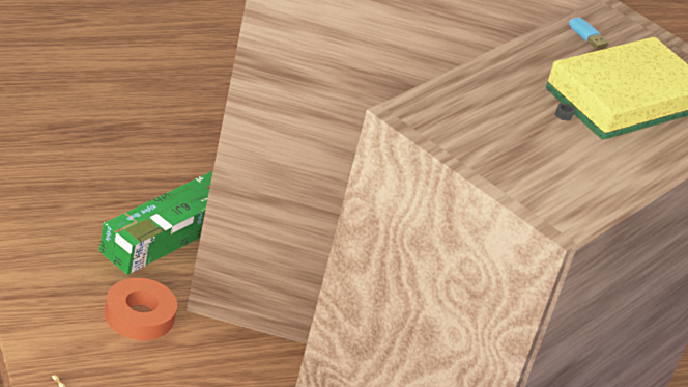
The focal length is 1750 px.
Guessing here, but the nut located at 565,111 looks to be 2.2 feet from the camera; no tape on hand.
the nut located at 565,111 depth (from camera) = 4.2 feet
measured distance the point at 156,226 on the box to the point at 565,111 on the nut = 2 feet
